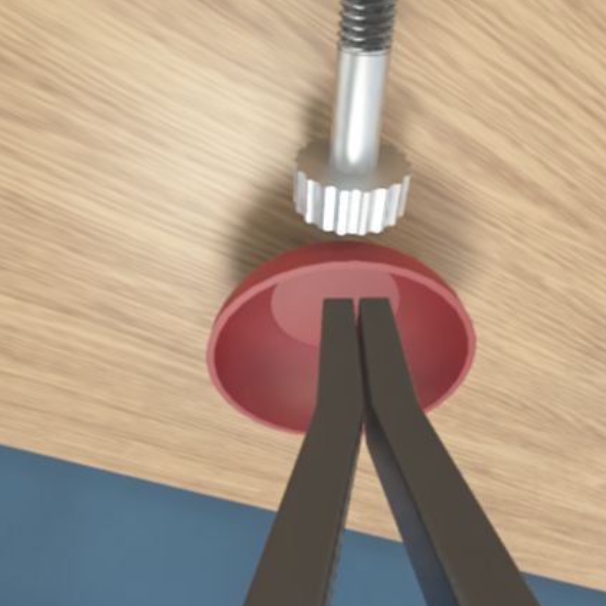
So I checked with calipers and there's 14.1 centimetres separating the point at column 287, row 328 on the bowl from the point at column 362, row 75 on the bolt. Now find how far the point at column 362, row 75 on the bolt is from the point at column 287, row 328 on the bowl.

You said it's 14.1 centimetres.

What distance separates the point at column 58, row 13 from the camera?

The depth is 16.4 centimetres.

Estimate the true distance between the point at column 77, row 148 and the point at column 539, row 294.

I get 22.1 centimetres.

